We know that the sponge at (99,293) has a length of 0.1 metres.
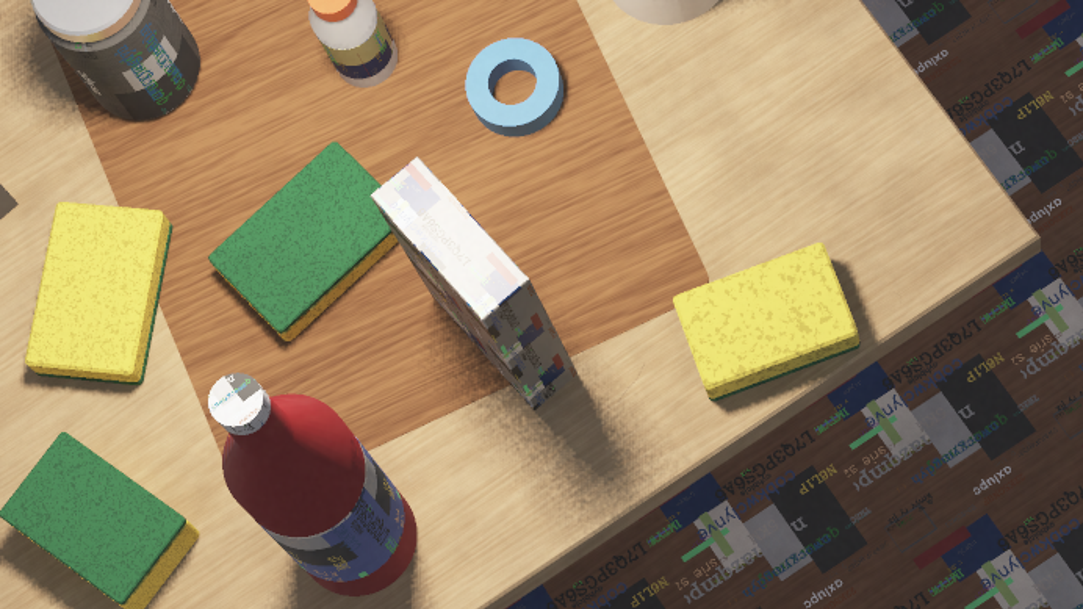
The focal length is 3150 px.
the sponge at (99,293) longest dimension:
0.1 metres.
